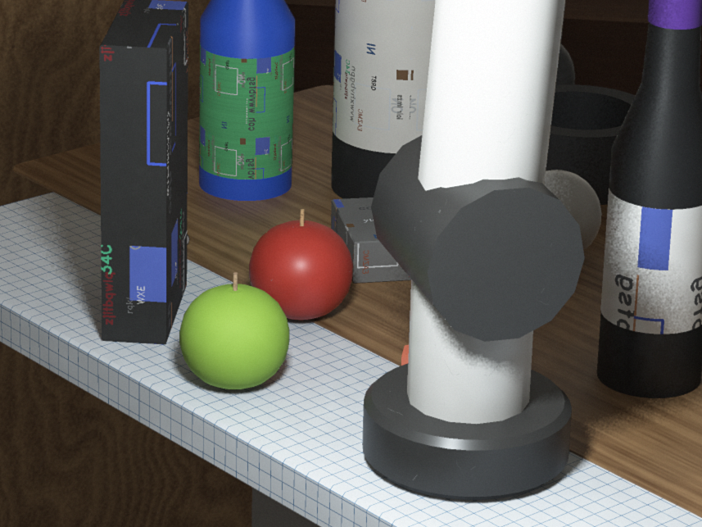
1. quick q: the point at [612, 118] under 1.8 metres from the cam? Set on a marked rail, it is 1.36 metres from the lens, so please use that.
Yes
